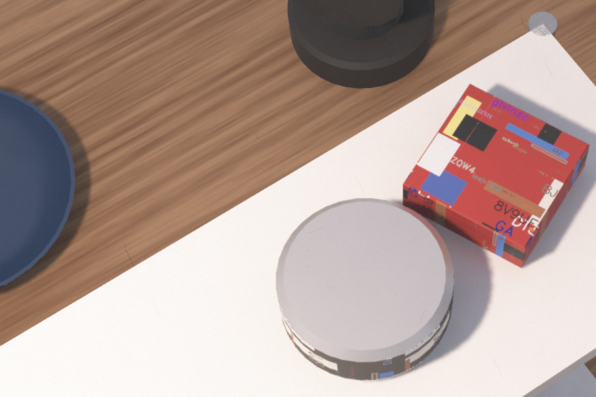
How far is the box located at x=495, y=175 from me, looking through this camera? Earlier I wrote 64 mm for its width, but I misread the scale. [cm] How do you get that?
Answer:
Actual size ≈ 7.1 cm
Opposite edges: (432, 140), (558, 208)
Size in the image = sqrt((558 - 432)^2 + (208 - 140)^2) = 143 px
Focal length ≈ 1470 px
Distance from the camera = focal length * actual size / size in the image = 1470 * 7.1 / 143 = 73.0 cm
